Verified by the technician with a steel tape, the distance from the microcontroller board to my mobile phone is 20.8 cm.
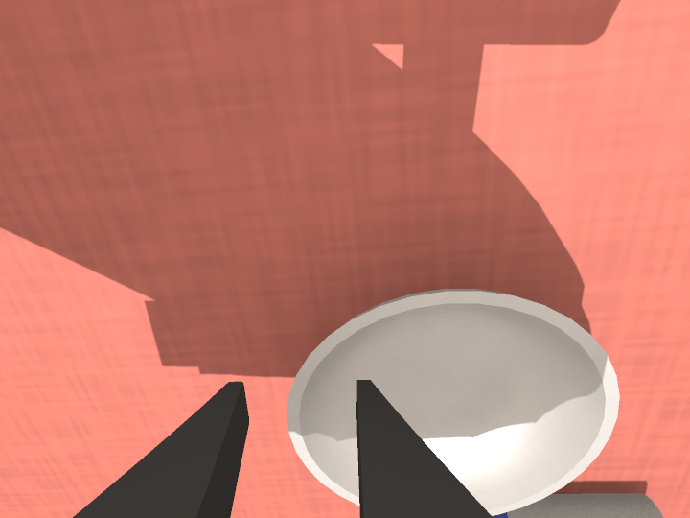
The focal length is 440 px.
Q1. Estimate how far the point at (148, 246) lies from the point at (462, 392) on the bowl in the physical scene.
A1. I'd say 9.1 cm.

